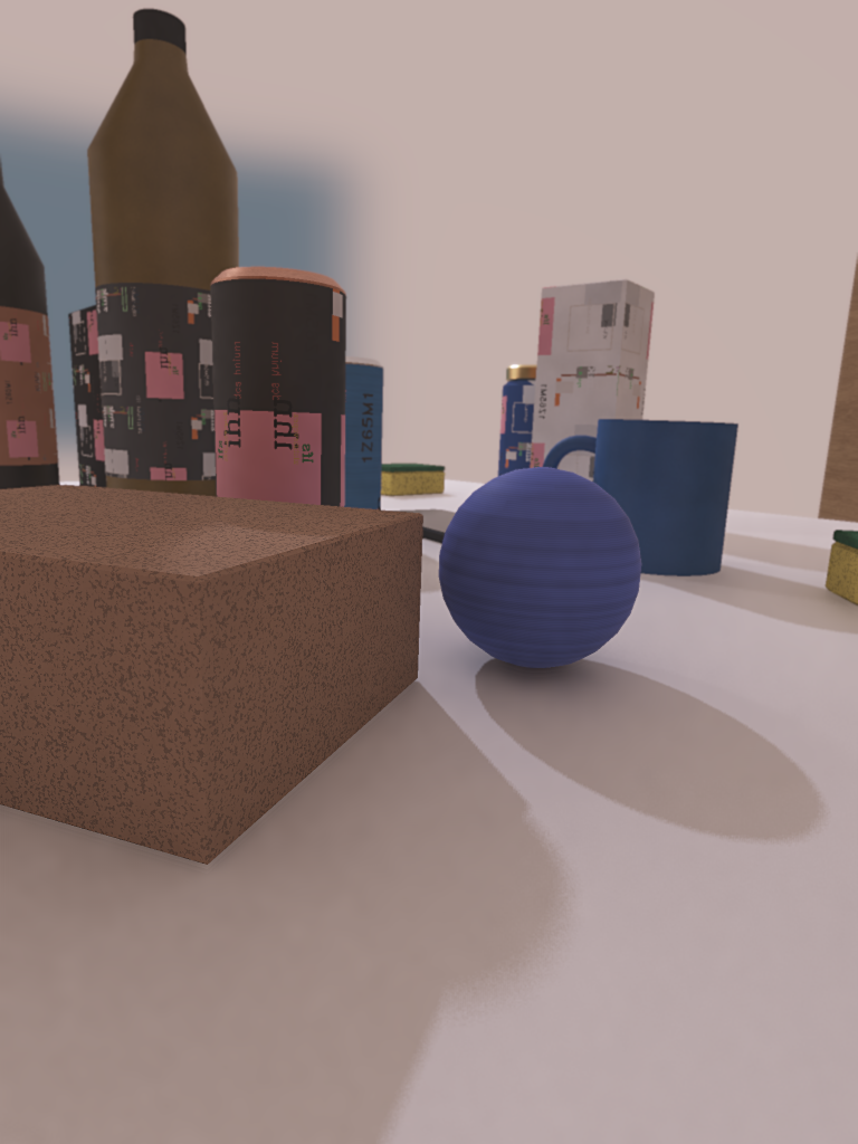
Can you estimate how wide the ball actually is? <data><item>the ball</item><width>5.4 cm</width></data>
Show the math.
Real size = 5.4 cm, as given
So the width is 5.4 cm.
